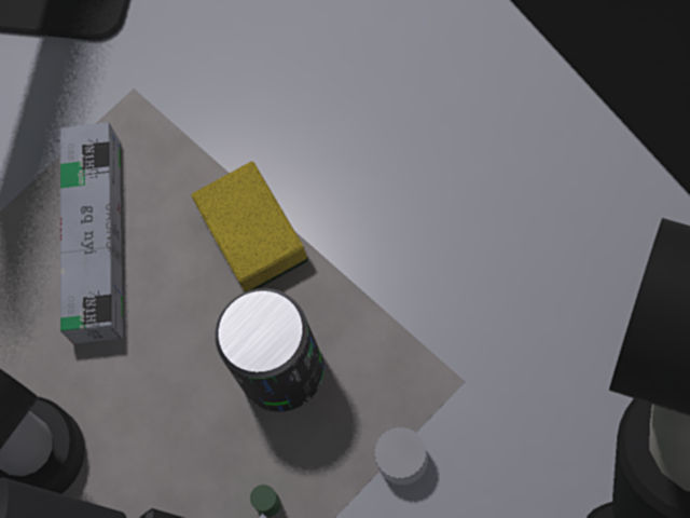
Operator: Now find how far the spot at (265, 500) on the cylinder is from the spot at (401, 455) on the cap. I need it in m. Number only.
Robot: 0.12
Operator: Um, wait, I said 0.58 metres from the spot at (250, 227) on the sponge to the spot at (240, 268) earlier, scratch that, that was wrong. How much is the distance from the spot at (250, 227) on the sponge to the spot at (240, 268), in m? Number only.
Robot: 0.04
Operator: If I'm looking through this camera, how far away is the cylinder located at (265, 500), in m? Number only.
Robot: 1.07
